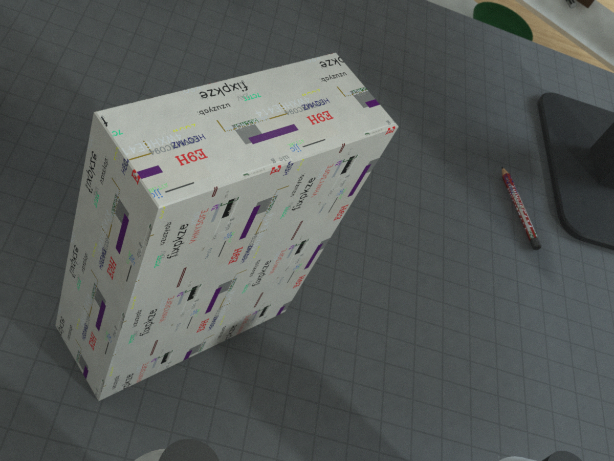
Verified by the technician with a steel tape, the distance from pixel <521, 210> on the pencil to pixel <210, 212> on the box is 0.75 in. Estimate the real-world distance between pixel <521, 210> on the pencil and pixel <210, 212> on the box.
I think there's been a mix-up: it looks like 18.3 in, not 0.75 in.
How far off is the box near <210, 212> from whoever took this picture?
about 15.9 in
